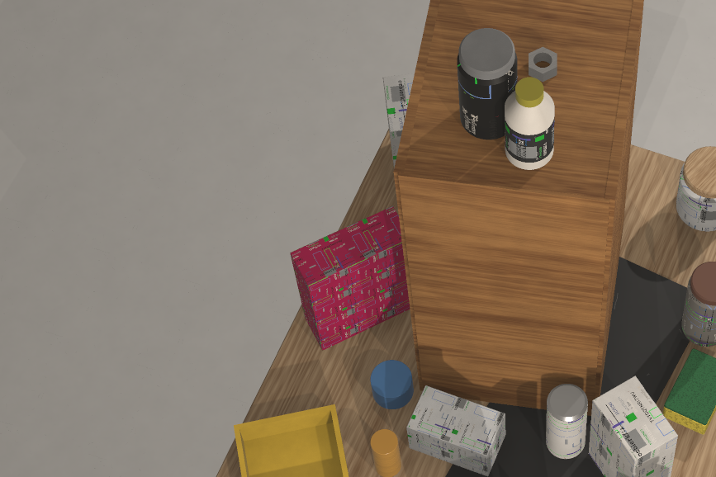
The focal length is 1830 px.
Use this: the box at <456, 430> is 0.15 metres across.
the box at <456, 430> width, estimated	0.15 metres
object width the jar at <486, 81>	0.08 metres
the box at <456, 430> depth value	2.93 metres
